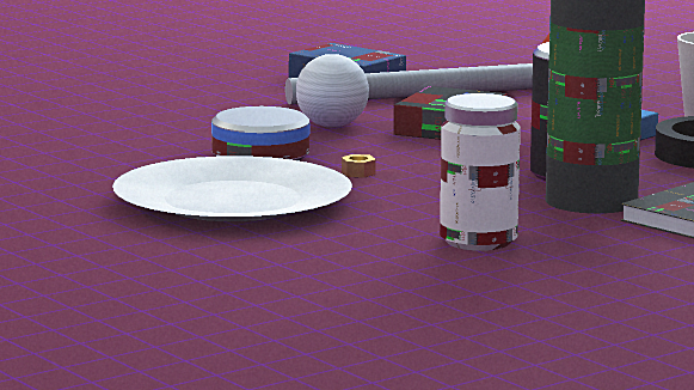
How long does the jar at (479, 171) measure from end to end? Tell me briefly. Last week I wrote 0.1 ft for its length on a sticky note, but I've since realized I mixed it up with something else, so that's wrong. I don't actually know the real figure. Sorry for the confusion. It measures roughly 0.4 ft.
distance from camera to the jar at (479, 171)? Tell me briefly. About 6.4 ft.
